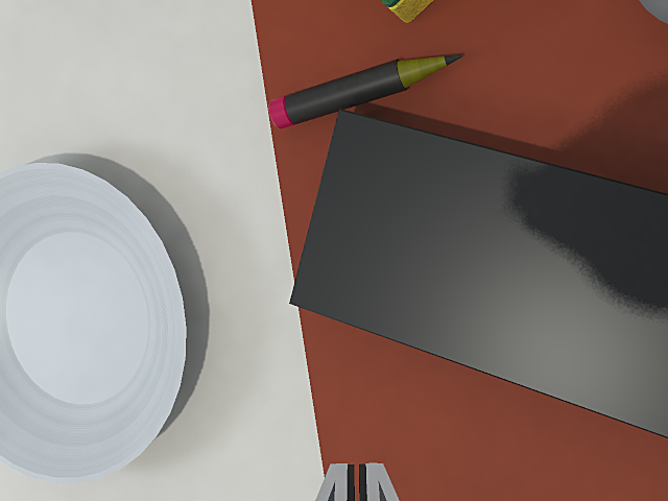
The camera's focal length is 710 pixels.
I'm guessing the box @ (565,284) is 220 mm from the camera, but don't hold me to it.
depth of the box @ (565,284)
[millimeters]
280 mm

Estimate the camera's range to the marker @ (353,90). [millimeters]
319 mm

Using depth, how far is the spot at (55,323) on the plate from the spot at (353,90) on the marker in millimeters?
215 mm

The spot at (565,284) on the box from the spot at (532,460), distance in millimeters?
87 mm

